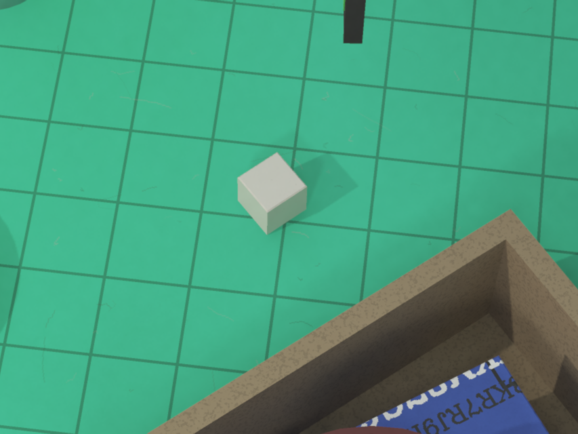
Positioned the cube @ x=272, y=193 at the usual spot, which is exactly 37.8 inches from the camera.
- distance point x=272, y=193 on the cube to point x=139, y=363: 3.9 inches
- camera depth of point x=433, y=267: 34.8 inches
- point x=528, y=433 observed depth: 33.7 inches
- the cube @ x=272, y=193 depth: 37.8 inches
